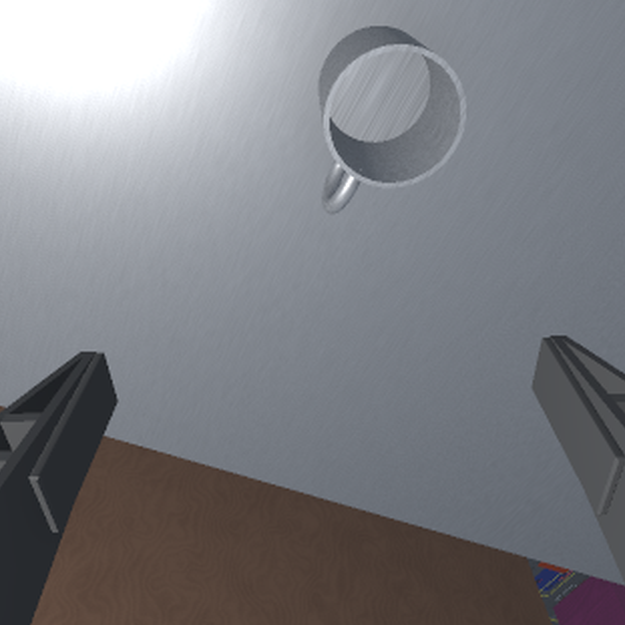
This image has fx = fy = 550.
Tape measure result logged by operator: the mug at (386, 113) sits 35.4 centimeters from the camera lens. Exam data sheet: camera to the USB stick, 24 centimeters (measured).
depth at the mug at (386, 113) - 35.4 centimeters.
